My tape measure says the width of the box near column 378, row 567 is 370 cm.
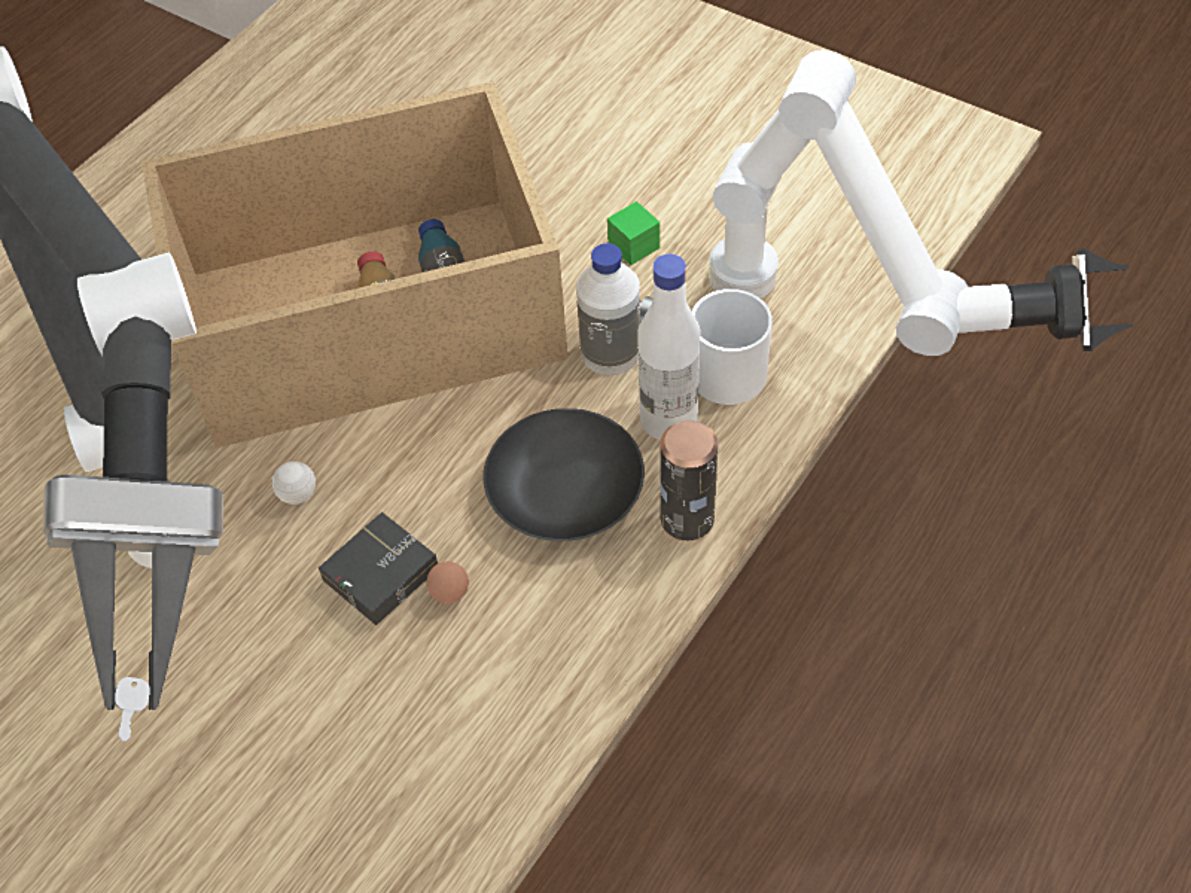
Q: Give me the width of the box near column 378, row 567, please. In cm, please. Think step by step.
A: 370 cm can't be right, so I'll go by the picture.
Depth ≈ 142.2 cm
Endpoints: (344, 599), (413, 535)
Apparent size = sqrt((413 - 344)^2 + (599 - 535)^2) = 94 px
Focal length ≈ 1490 px
Physical size = depth * apparent size / focal length = 142.2 * 94 / 1490 = 9.0 cm
